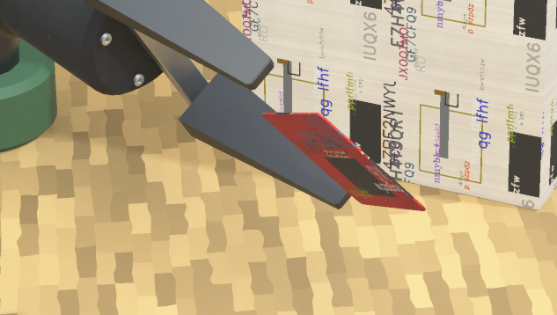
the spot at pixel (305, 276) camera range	48.1in
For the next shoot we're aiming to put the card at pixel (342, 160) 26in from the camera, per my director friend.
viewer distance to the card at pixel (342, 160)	39.8in
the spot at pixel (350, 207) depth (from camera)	50.4in
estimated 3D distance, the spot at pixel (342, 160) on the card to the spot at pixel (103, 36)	4.5in
